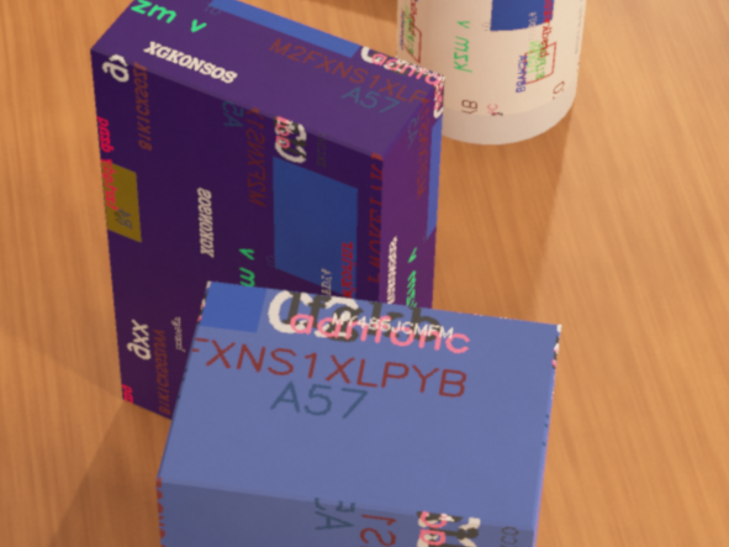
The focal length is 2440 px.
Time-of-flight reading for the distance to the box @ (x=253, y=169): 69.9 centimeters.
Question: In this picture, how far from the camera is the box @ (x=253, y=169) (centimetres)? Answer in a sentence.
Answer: The depth is 69.9 centimeters.

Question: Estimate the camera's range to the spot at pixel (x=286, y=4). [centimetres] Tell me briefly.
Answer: 94.9 centimeters from the camera.

